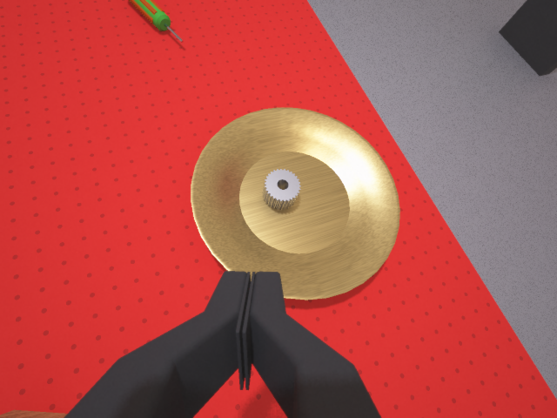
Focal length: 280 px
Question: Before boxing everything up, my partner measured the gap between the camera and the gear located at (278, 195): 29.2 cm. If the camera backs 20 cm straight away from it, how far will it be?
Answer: 49.2 cm.

